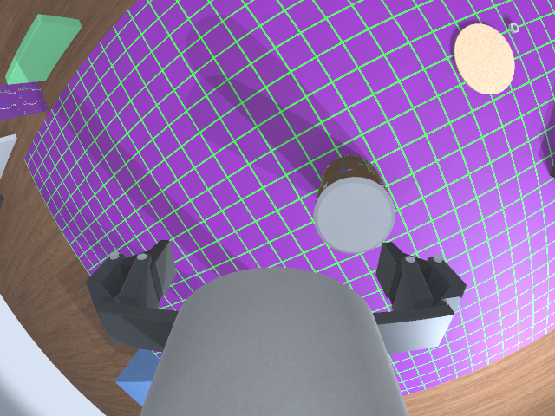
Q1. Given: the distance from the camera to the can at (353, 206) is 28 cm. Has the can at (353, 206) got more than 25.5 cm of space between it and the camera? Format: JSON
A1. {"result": true}

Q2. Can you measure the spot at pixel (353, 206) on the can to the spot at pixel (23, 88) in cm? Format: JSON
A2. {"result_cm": 204.9}

